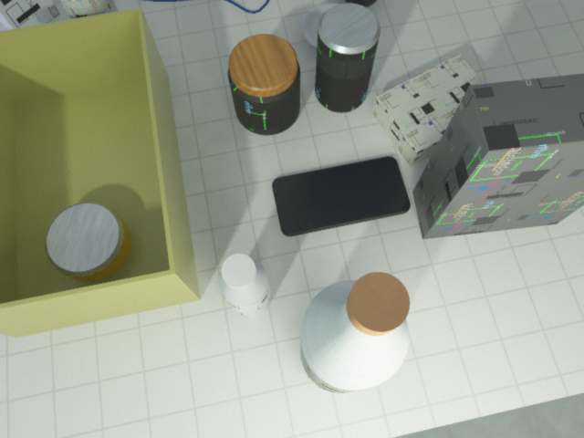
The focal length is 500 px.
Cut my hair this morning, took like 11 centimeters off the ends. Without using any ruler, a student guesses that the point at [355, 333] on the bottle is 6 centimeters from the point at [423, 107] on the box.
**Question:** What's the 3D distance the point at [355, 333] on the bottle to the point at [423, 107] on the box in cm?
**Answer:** 39

